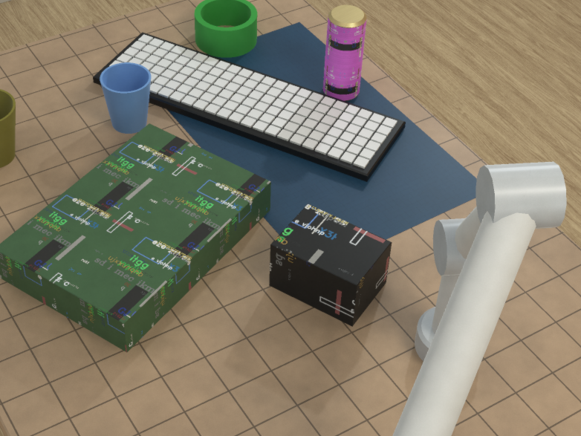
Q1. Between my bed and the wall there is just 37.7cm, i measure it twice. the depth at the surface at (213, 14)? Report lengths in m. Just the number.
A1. 1.65

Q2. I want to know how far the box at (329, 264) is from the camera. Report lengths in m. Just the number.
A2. 1.22

